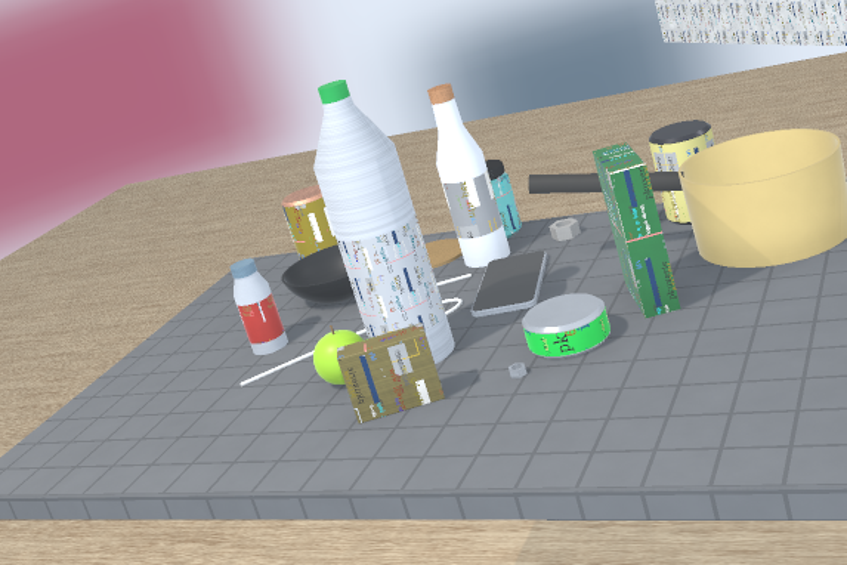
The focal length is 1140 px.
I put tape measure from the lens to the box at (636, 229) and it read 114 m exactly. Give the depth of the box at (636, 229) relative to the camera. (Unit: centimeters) I think there's been a mix-up: it looks like 114 cm, not 114 m.
